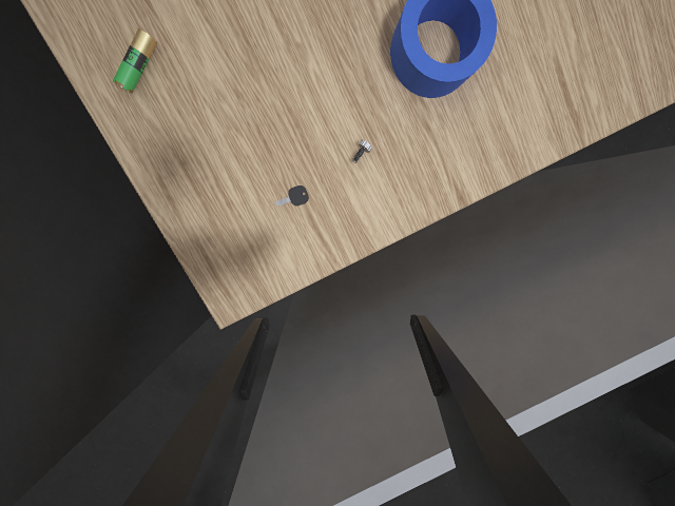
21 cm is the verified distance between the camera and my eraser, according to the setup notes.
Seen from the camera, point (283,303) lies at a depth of 111 cm.
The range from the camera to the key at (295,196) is 38 cm.
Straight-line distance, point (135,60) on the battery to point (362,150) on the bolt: 29 cm.
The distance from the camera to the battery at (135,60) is 33 cm.
